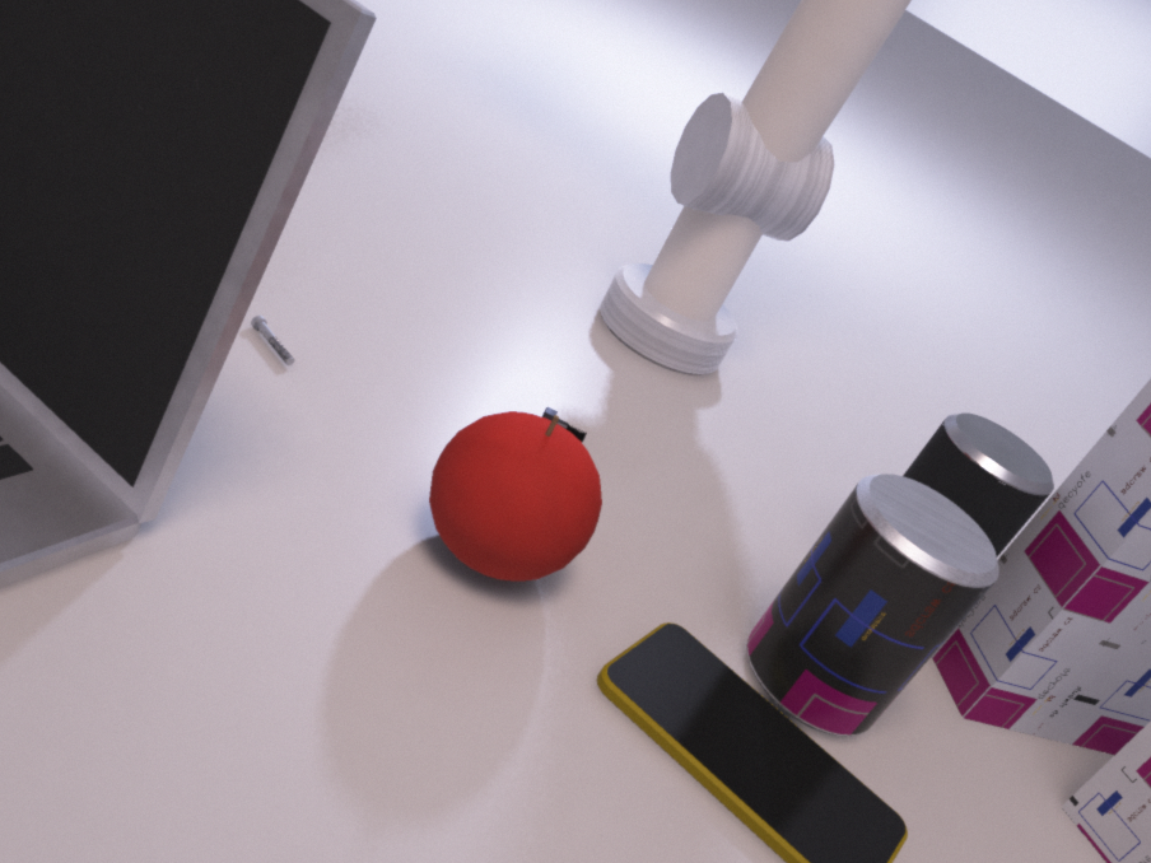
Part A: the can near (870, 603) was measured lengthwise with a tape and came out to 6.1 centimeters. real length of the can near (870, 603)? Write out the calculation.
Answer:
Physical size ~ 6.1 cm, as given
There's nothing to calculate: the length is 6.1 cm.
